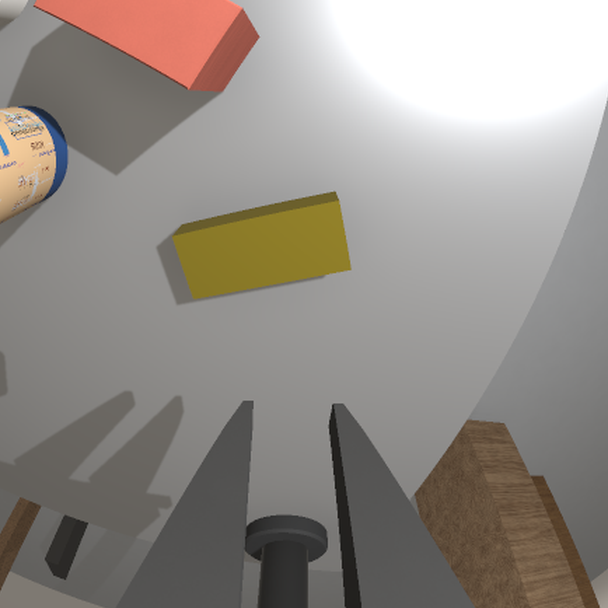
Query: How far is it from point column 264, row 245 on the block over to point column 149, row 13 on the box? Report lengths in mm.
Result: about 132 mm
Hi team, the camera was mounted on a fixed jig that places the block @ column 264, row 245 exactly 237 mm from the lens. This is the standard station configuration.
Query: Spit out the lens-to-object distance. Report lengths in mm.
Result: 237 mm
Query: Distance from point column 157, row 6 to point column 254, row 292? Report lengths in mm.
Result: about 191 mm
